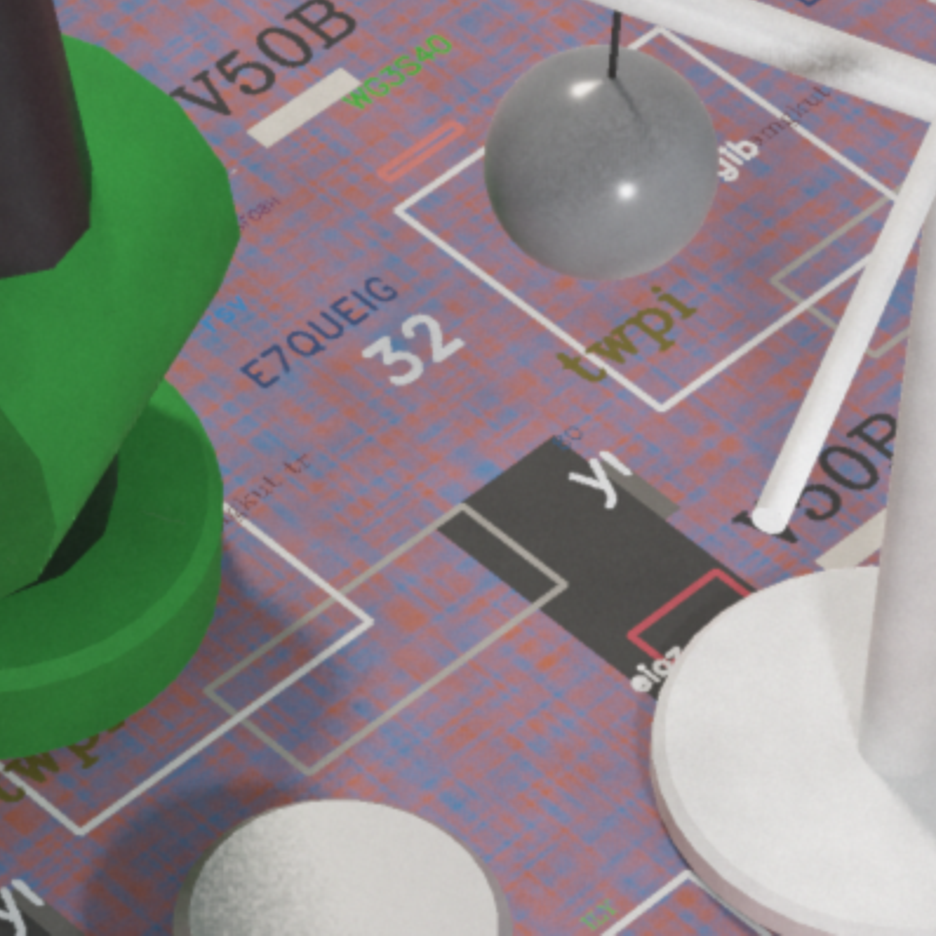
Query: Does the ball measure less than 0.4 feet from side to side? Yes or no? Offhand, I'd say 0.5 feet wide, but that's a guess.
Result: yes
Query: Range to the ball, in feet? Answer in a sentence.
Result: It's about 6.3 feet away.
